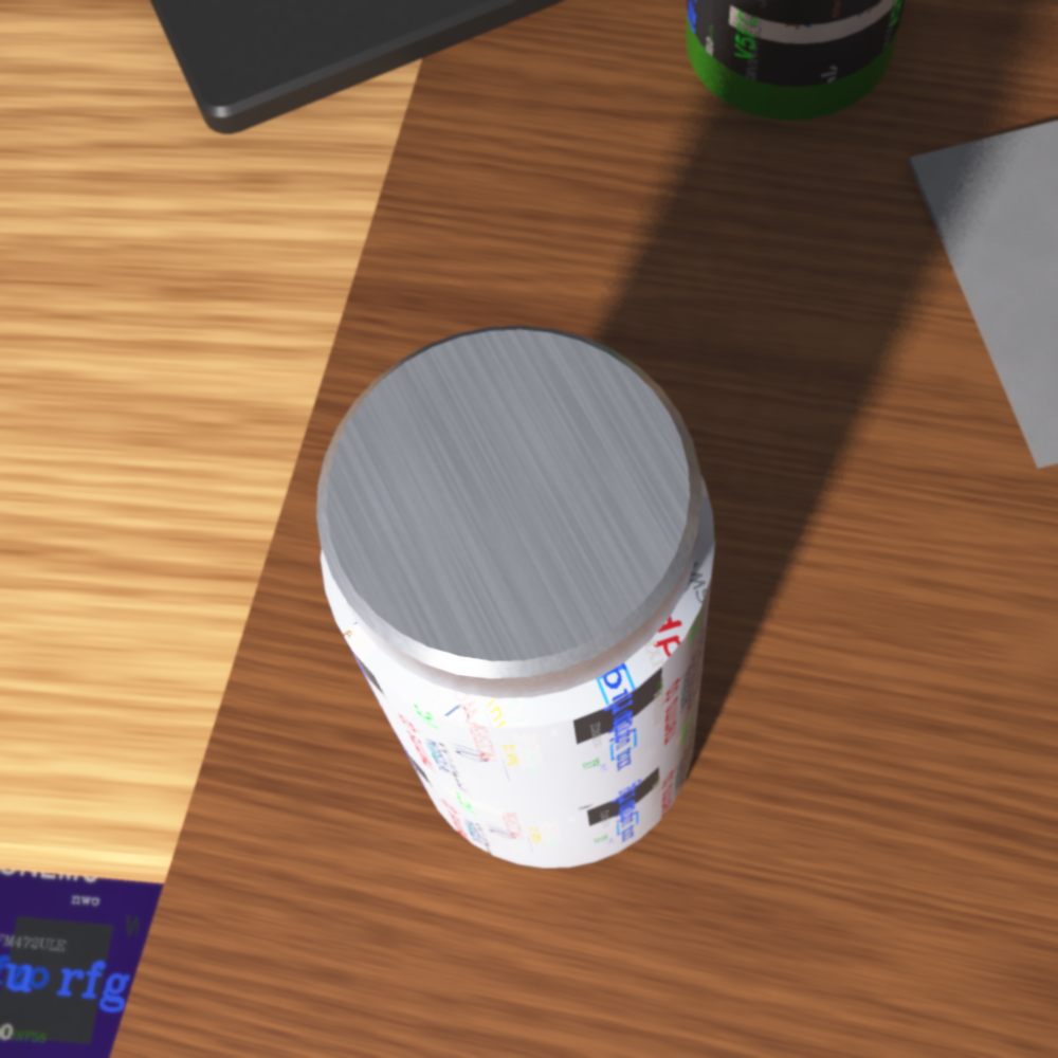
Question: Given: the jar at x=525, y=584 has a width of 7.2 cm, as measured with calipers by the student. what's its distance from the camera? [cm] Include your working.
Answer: Actual span = 7.2 cm (given)
Edges: (336, 617), (710, 577)
Span in the image = sqrt((710 - 336)^2 + (617 - 577)^2) = 376 px
Focal length ≈ 1580 px
Distance = focal length * actual span / span in the image = 1580 * 7.2 / 376 = 30.3 cm
